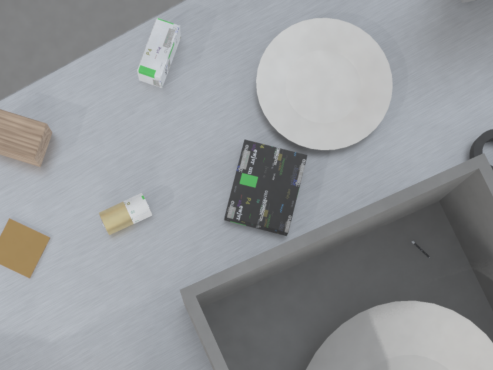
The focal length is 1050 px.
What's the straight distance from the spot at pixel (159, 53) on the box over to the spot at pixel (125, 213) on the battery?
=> 171 mm
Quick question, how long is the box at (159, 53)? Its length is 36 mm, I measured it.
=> 36 mm
